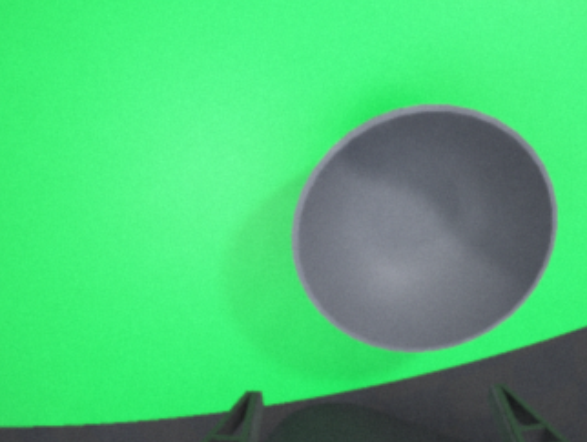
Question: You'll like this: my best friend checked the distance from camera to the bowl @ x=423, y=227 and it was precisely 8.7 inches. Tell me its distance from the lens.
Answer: The bowl @ x=423, y=227 is at a depth of 8.7 inches.

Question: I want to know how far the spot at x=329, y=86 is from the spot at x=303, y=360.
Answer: The Euclidean distance from the spot at x=329, y=86 to the spot at x=303, y=360 measures 5.8 inches.

